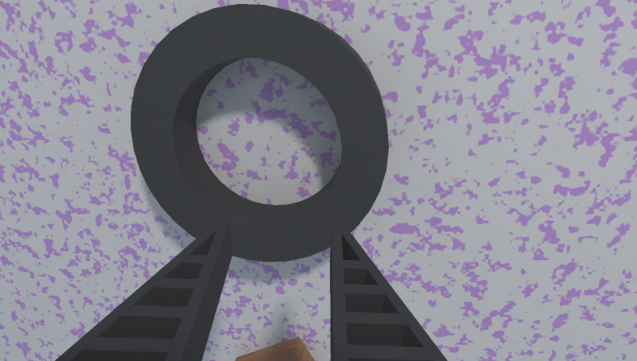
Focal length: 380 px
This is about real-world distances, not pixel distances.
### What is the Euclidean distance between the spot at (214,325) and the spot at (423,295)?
12.9 centimetres

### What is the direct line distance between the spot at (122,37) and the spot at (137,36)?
~0.8 centimetres

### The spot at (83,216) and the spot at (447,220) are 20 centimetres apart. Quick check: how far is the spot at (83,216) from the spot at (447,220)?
I get 20 centimetres.

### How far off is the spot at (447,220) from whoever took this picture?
Depth: 18.6 centimetres.

